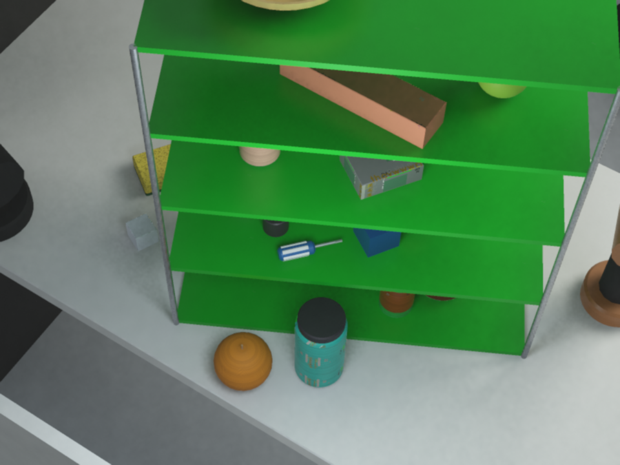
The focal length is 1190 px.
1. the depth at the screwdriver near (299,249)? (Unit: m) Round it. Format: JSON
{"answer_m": 1.6}
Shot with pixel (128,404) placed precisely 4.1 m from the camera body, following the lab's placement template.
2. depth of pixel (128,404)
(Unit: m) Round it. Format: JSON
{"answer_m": 4.1}
